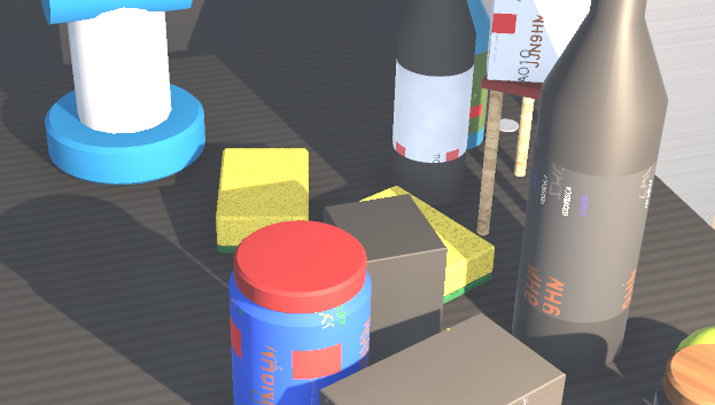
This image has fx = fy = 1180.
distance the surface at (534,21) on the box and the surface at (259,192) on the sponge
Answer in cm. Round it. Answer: 24 cm
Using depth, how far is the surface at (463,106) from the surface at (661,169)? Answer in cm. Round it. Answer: 121 cm
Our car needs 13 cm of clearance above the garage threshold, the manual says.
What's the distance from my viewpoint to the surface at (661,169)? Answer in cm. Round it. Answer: 204 cm
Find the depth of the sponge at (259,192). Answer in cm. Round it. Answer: 90 cm
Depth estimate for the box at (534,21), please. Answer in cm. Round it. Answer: 82 cm
